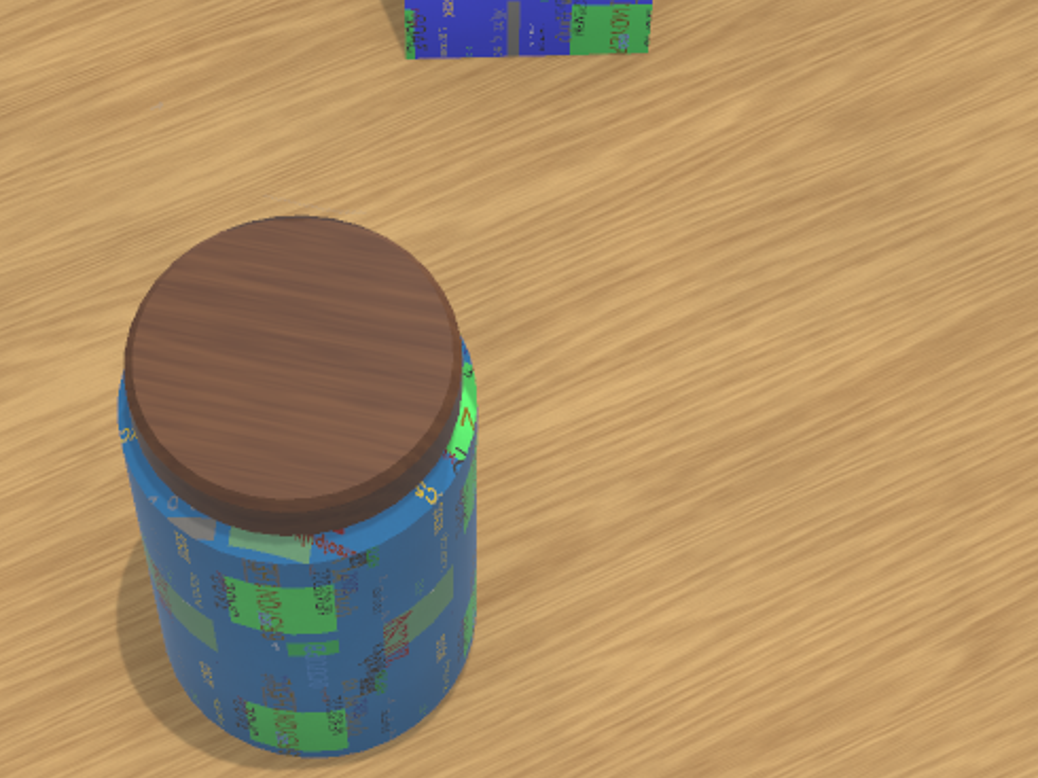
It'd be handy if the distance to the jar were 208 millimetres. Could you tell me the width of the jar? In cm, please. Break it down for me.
Depth ≈ 60.6 cm
Endpoints: (132, 487), (475, 487)
Span in the image = 475 - 132 = 343 px
Focal length ≈ 2810 px
Real span = depth × span in the image / focal length = 60.6 × 343 / 2810 = 7.4 cm
